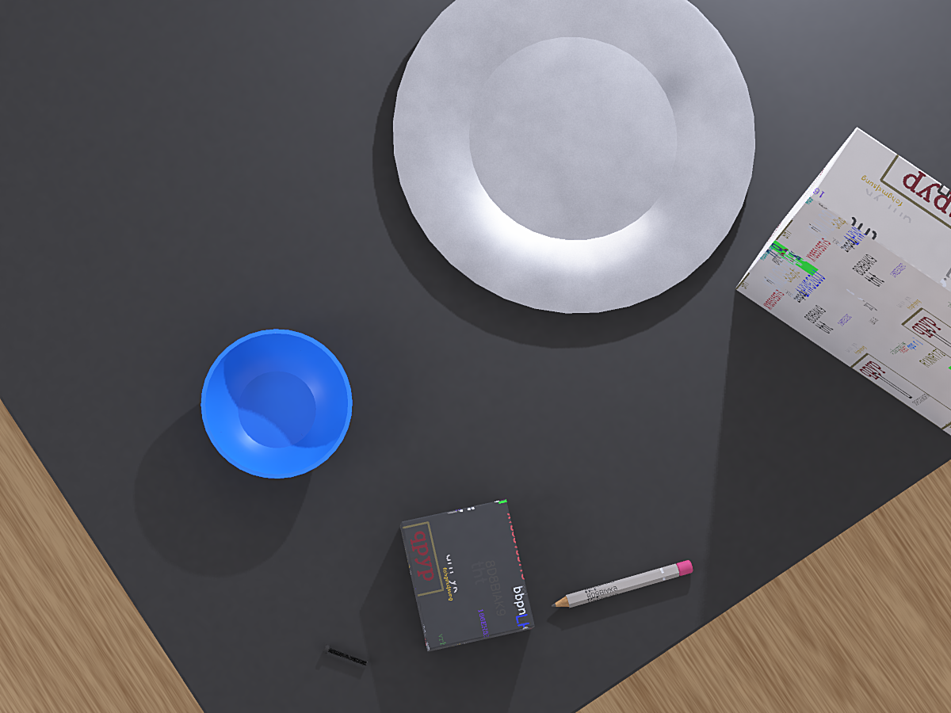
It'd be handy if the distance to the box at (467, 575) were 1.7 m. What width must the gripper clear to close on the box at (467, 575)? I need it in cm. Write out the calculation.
Depth ~ 200.9 cm
Opposite edges: (414, 586), (520, 563)
Span in the image = sqrt((520 - 414)**2 + (586 - 563)**2) = 108 px
Focal length ~ 2880 px
Actual span = depth * span in the image / focal length = 200.9 * 108 / 2880 = 7.5 cm
